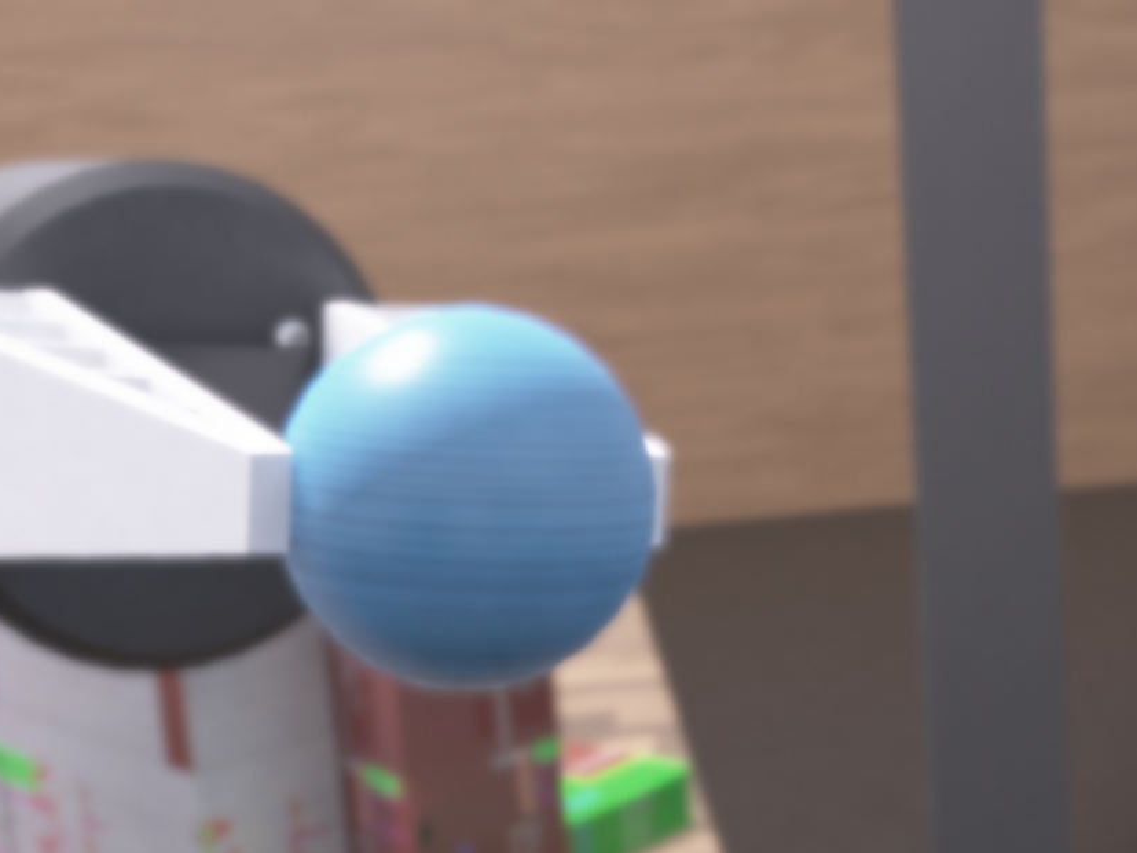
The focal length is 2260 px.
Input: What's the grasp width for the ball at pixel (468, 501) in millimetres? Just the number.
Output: 37
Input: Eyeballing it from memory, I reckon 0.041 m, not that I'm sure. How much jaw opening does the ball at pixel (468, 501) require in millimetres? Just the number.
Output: 37
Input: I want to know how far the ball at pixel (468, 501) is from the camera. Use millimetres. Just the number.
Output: 217
